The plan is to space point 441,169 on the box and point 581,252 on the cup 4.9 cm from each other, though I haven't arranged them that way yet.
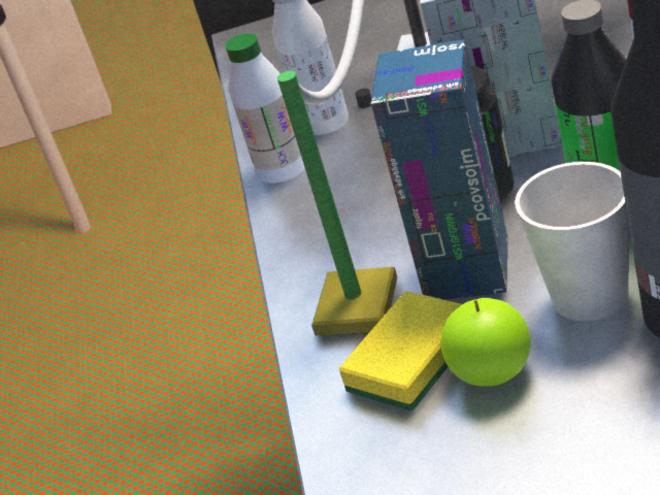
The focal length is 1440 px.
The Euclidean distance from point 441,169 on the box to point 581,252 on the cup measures 12.1 cm.
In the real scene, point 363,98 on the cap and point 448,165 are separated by 35.9 cm, point to point.
